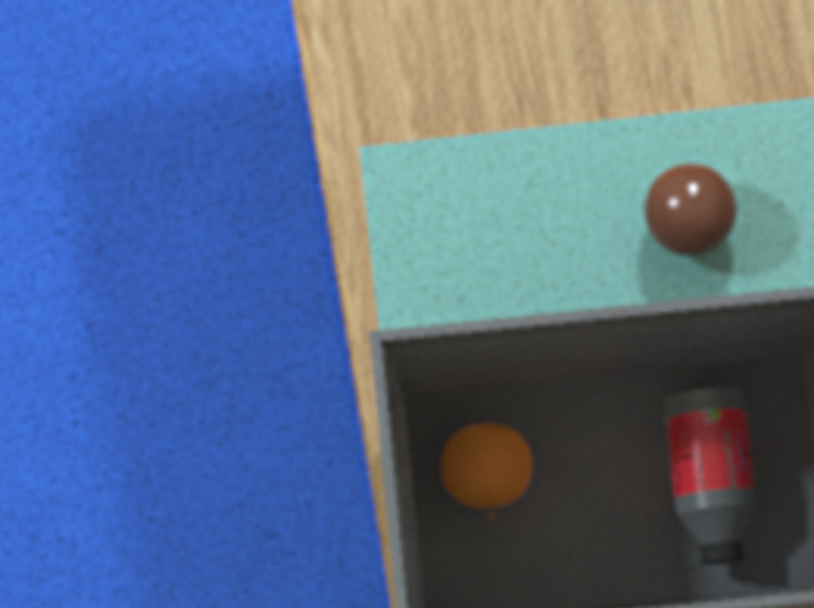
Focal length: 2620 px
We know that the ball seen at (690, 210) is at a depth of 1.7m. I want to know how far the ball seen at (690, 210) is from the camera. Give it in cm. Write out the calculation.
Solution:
Depth = 170.0 cm (as stated)
No estimate is needed, so the answer is 170.0 cm.
